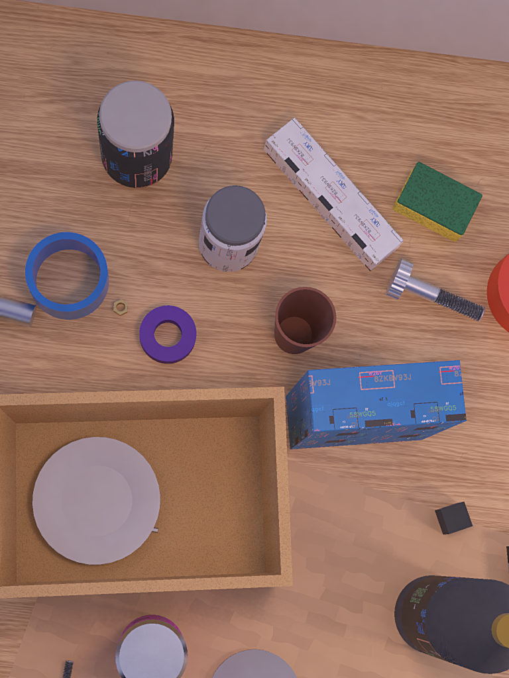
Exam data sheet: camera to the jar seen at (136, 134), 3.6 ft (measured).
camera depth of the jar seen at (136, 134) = 3.6 ft.
